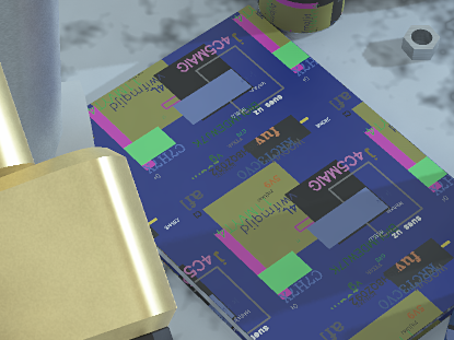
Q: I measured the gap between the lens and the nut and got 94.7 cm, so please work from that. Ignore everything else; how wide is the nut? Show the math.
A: Distance from the camera ≈ 94.7 cm, as given
Edges: (403, 42), (438, 42)
Apparent span = 438 - 403 = 35 px
Focal length ≈ 1790 px
Actual span = distance from the camera × apparent span / focal length = 94.7 × 35 / 1790 = 1.9 cm
